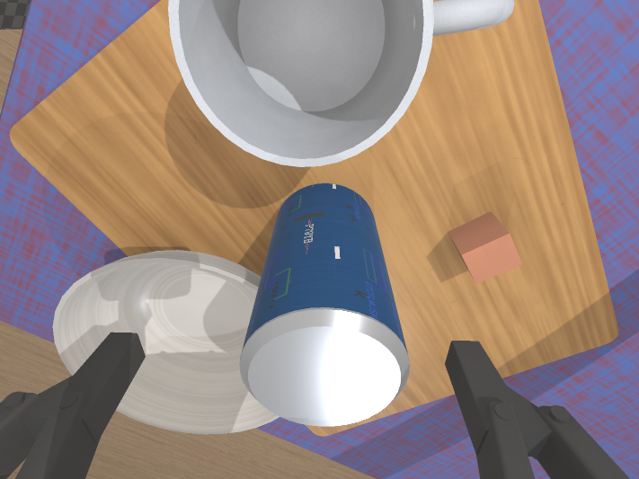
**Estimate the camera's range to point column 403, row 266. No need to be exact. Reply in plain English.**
The distance from the camera to point column 403, row 266 is 26 cm.

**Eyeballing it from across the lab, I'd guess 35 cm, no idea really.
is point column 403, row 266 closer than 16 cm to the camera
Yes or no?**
no

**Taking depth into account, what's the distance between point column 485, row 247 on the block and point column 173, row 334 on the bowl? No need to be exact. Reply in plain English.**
A string stretched from point column 485, row 247 on the block to point column 173, row 334 on the bowl would measure 24 cm.

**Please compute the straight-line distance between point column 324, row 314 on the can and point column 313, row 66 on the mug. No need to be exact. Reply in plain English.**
The segment joining point column 324, row 314 on the can and point column 313, row 66 on the mug has a length of 13 cm.

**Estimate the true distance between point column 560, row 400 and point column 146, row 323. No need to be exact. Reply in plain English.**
The segment joining point column 560, row 400 and point column 146, row 323 has a length of 38 cm.

